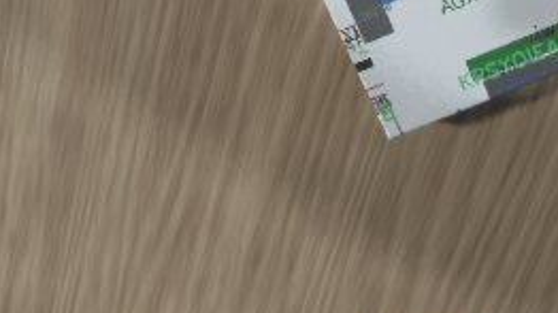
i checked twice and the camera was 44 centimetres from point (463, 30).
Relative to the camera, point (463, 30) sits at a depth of 44 centimetres.
